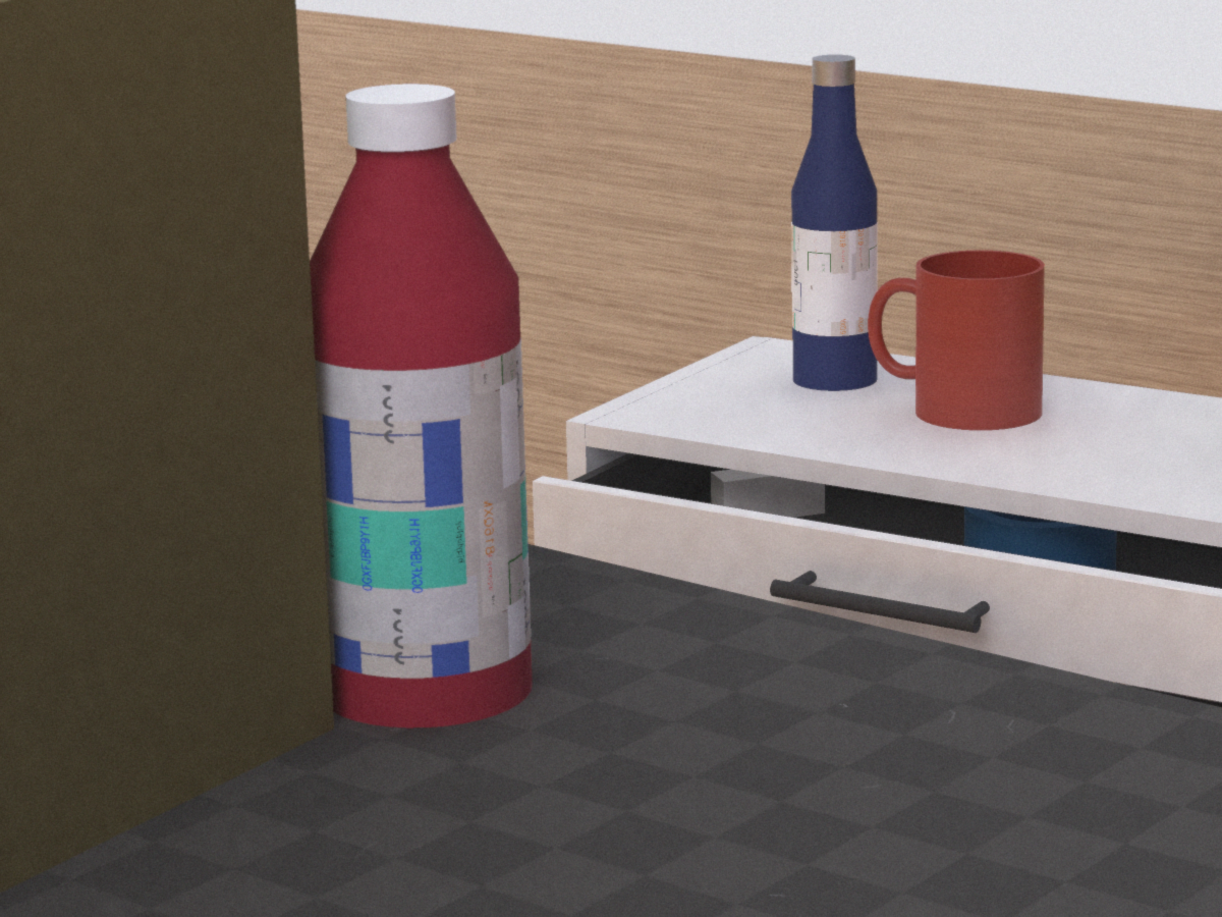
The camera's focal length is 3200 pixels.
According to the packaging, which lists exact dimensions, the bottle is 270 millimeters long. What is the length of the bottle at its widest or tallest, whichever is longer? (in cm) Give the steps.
Real size: about 27.0 cm (from the question)
There's nothing to calculate: the length is 27.0 cm.
